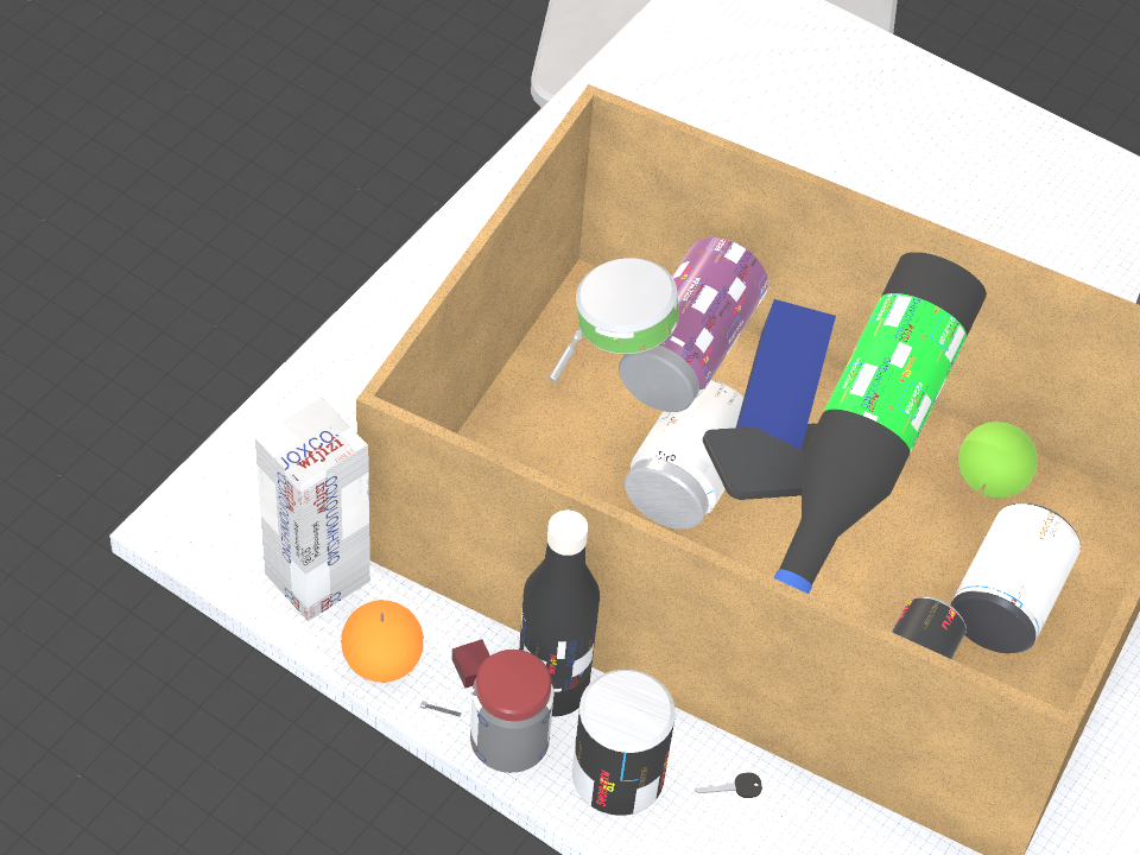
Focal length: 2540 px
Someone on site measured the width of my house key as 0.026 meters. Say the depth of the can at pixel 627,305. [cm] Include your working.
True size ≈ 8.4 cm
Edge pixels: (577, 312), (677, 299)
Size in the image = √((677 - 577)² + (312 - 299)²) = 101 px
Depth = focal length · true size / size in the image = 2540 · 8.4 / 101 = 211.2 cm
